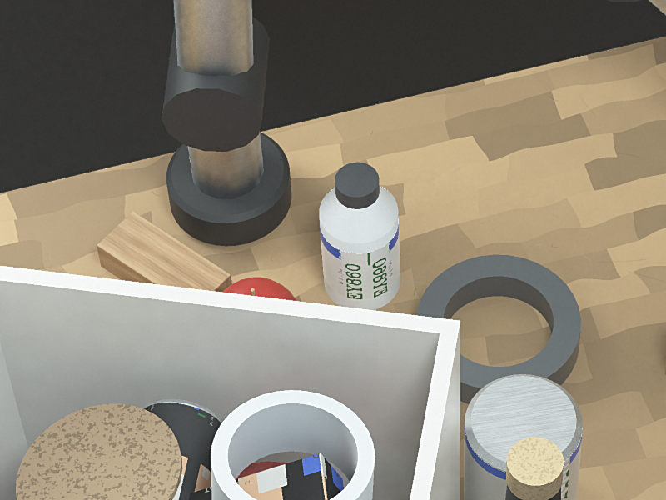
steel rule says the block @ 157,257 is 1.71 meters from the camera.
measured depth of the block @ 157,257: 1.71 meters
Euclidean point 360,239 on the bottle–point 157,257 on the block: 0.16 meters
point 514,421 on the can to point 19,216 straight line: 0.45 meters
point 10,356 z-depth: 1.53 meters
